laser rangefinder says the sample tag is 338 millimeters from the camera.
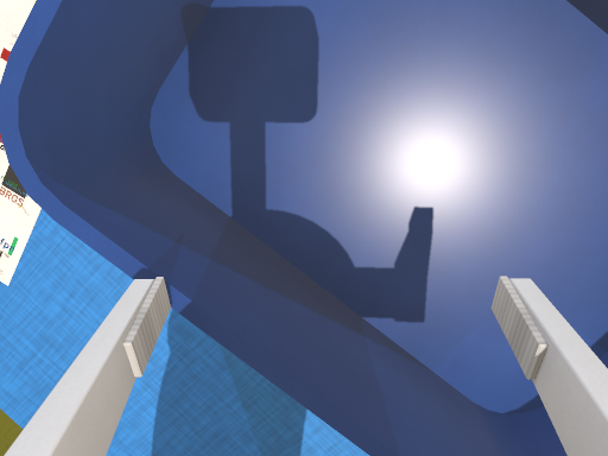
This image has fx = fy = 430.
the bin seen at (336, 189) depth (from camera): 211 millimeters
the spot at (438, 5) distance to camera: 188 millimeters
